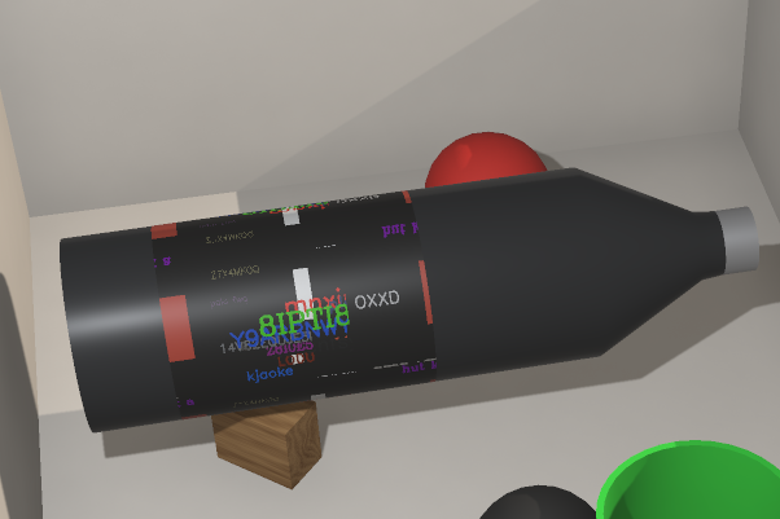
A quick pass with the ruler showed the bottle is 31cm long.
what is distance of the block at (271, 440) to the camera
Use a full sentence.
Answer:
Along the camera's viewing axis, the block at (271, 440) is 95.1cm out.
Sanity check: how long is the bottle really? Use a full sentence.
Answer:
Along its longest axis, the bottle measures 31cm.
